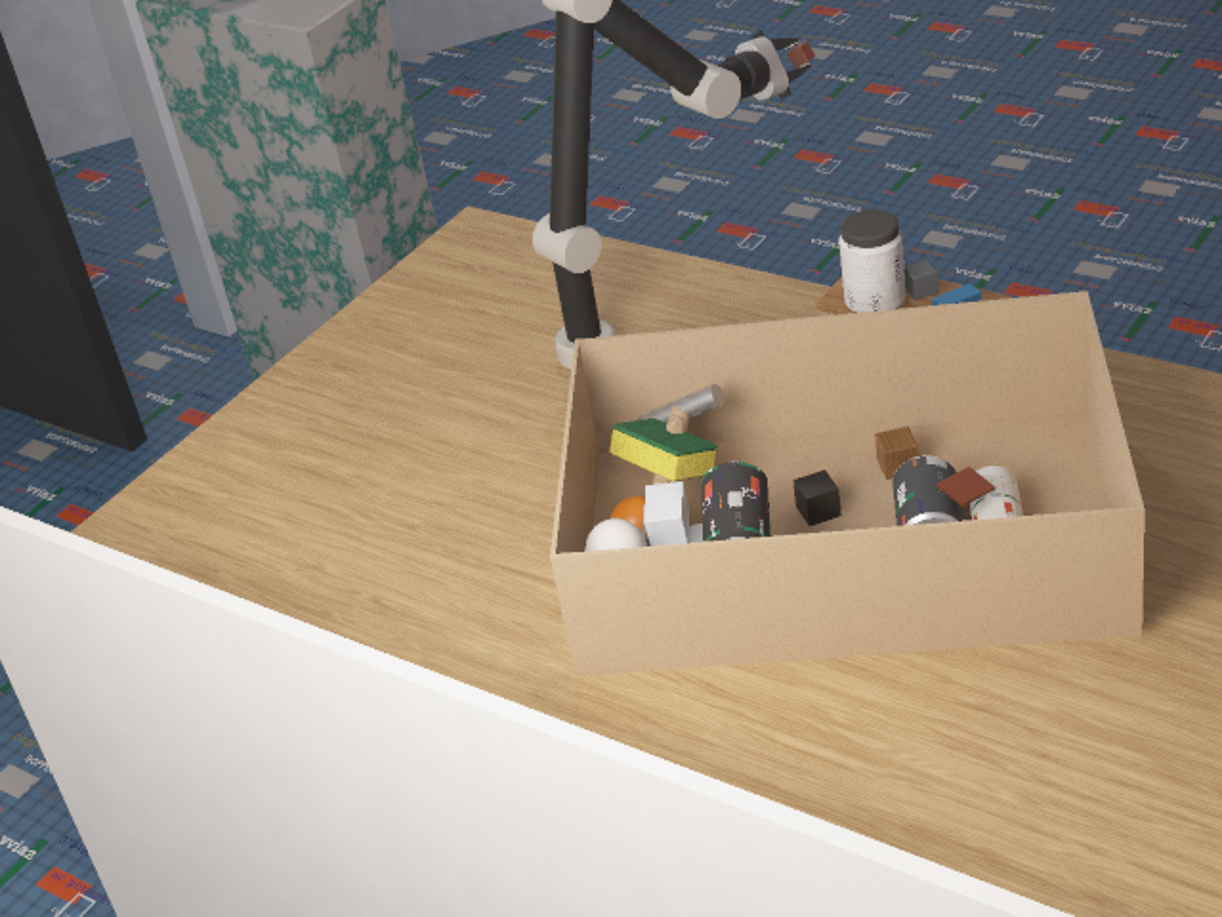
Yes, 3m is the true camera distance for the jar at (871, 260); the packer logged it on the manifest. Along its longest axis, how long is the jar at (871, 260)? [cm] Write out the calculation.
Depth ~ 300.0 cm (your figure)
Opposite edges: (868, 210), (875, 309)
Apparent size = sqrt((875 - 868)**2 + (309 - 210)**2) = 99 px
Focal length ~ 1970 px
Real size = depth * apparent size / focal length = 300.0 * 99 / 1970 = 15.1 cm
